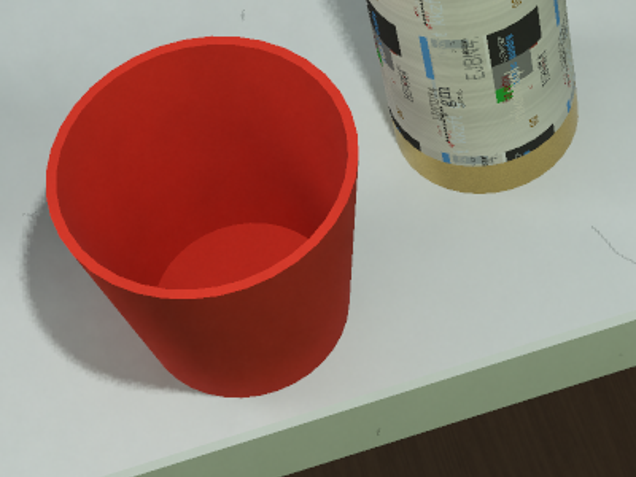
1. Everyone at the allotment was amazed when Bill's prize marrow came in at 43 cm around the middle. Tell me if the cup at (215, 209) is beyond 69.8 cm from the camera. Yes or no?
yes
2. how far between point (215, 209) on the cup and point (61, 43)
About 9.6 cm, straight-line.
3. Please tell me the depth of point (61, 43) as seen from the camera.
Roughly 91.2 cm from the viewpoint.
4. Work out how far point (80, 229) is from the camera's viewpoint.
Depth: 79.5 cm.
